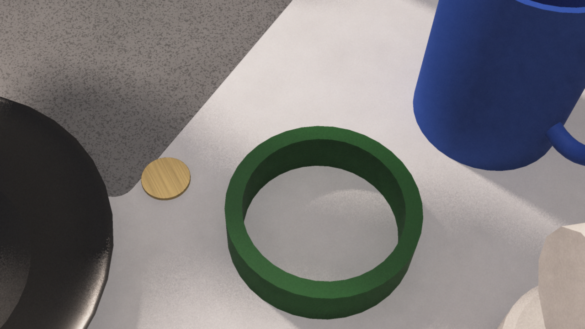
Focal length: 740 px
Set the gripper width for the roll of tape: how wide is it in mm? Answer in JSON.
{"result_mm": 90}
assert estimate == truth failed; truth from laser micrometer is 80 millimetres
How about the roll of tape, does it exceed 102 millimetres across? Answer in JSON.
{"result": false}
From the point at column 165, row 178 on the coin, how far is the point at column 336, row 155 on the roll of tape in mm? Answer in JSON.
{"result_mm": 77}
